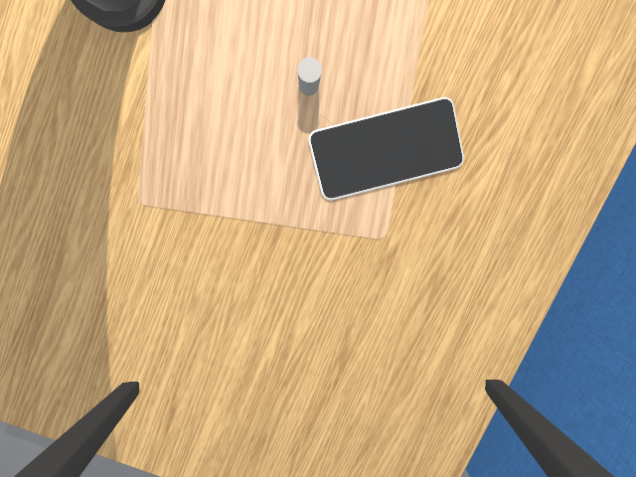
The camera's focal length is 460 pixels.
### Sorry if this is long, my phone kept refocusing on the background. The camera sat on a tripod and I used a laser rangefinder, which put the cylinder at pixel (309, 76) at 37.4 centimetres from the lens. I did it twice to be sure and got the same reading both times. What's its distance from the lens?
37.4 centimetres

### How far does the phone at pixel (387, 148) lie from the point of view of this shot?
about 45.9 centimetres

